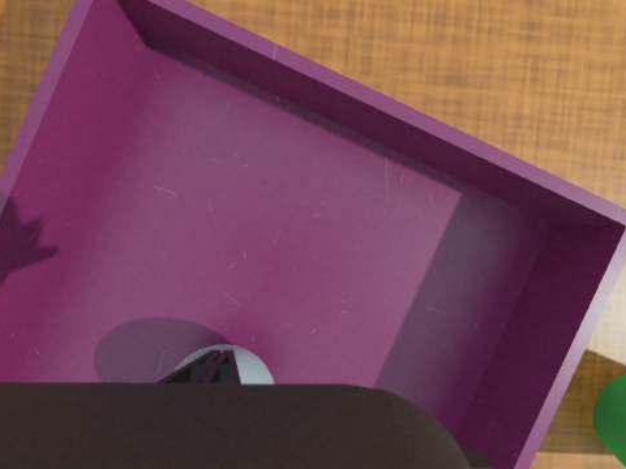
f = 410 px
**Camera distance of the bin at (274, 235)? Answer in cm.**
23.4

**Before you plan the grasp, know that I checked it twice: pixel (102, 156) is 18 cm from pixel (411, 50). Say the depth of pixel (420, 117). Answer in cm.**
17.4

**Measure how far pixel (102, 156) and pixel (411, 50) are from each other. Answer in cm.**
18

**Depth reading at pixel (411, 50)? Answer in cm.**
22.8

